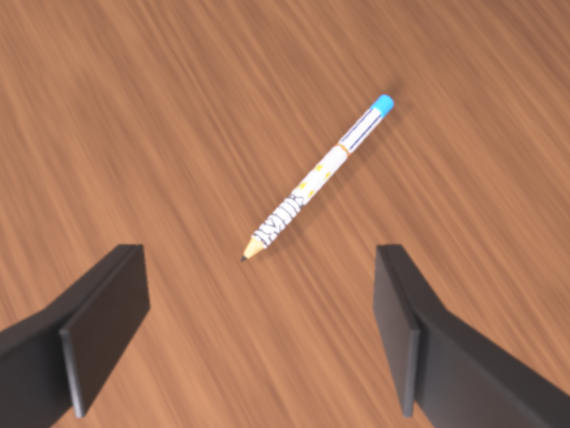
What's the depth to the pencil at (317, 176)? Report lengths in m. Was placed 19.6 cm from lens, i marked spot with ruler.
0.196 m
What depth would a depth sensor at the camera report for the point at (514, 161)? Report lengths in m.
0.216 m
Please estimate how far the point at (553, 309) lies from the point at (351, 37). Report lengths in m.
0.159 m
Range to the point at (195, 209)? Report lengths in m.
0.194 m
